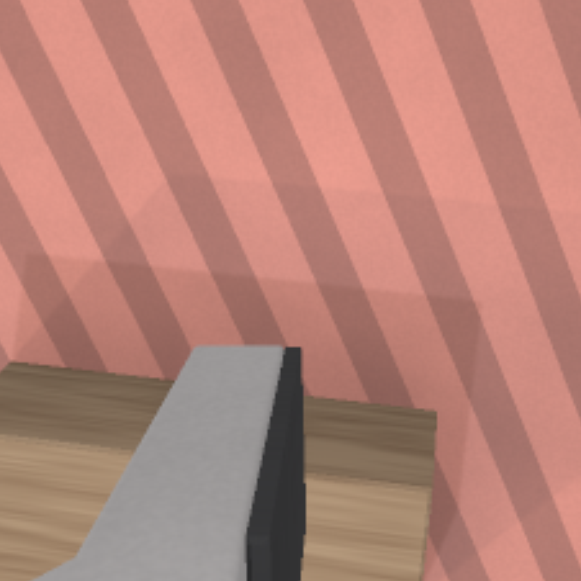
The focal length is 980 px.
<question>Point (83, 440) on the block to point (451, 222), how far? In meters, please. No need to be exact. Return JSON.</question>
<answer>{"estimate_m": 0.07}</answer>
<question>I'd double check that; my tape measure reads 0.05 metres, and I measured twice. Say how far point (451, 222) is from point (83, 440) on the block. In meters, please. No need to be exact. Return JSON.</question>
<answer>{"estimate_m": 0.05}</answer>
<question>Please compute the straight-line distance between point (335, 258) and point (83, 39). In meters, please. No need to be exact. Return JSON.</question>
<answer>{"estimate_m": 0.04}</answer>
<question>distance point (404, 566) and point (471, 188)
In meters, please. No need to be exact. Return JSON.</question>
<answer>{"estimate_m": 0.04}</answer>
